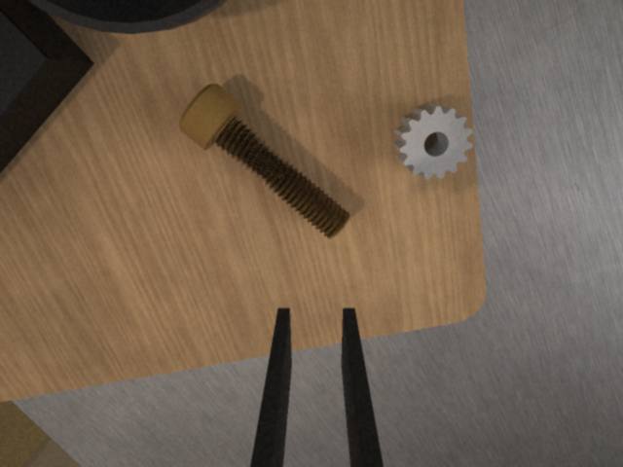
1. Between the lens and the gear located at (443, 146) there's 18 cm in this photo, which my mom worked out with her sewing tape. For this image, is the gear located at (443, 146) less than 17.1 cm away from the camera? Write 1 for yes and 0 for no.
0
